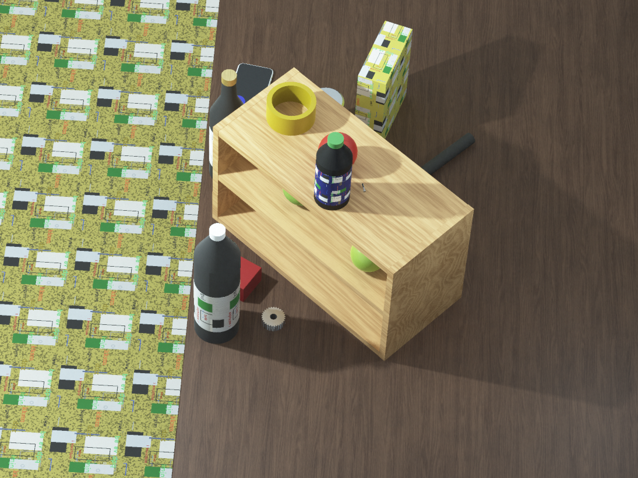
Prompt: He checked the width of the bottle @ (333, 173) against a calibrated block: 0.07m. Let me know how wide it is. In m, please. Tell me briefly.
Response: Measured across, the bottle @ (333, 173) comes to 0.07m.

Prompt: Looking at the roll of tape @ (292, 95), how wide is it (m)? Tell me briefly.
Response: Measured across, the roll of tape @ (292, 95) comes to 0.1m.

